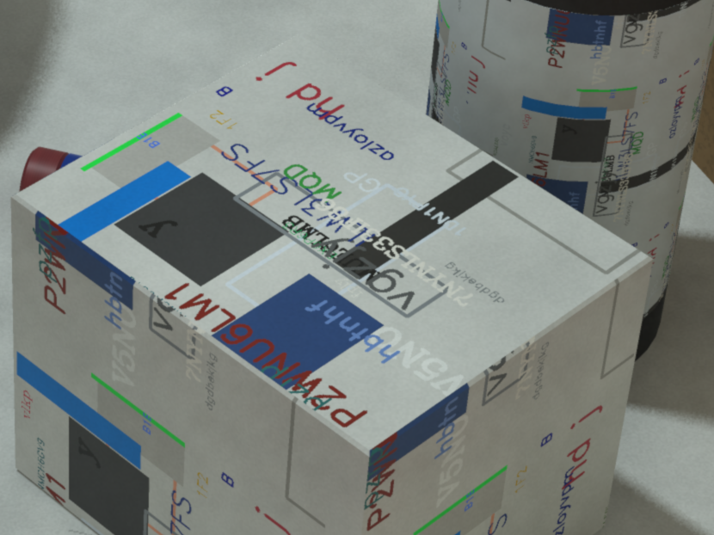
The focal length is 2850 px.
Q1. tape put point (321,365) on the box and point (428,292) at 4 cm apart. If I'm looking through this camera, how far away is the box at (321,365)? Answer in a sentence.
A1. That's 70.5 cm.

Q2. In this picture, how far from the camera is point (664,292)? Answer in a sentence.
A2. The depth is 86.4 cm.

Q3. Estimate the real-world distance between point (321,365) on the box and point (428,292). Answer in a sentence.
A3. It's 4 cm.

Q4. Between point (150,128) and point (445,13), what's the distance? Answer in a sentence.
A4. It comes to 9.2 cm.

